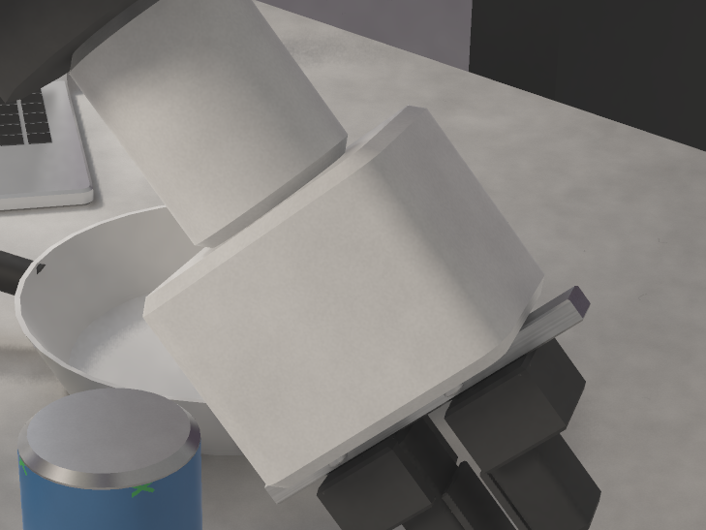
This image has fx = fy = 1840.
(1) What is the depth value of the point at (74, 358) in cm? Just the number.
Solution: 101.3
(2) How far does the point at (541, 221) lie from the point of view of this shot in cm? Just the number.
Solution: 119.5
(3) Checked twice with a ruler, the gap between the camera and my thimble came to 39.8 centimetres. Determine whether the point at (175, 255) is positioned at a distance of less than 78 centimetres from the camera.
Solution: no
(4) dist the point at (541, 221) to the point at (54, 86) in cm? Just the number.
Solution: 39.4
